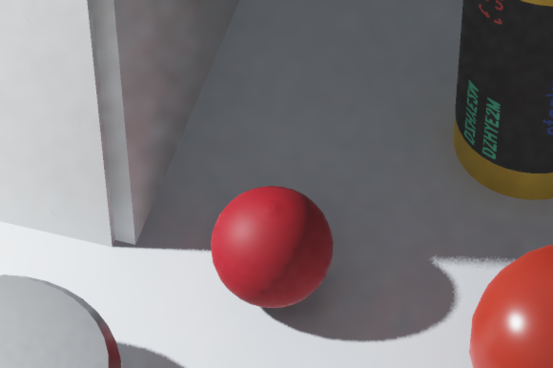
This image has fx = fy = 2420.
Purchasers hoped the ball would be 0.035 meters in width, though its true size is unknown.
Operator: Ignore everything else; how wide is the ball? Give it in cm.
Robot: 4.2 centimetres
